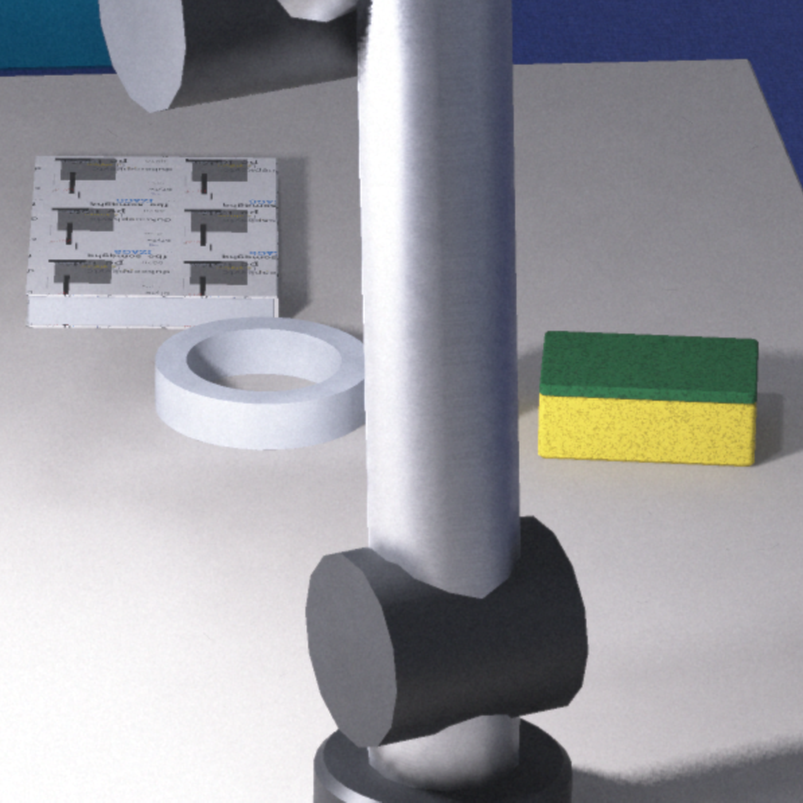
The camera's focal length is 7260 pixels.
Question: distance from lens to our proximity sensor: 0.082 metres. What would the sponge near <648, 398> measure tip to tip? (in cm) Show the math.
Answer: Distance from the camera ≈ 347.4 cm
Edge pixels: (539, 394), (757, 403)
Size in pixels = √((757 − 539)² + (403 − 394)²) = 218 px
True size = distance from the camera × size in pixels ÷ focal length = 347.4 × 218 ÷ 7260 = 10.4 cm
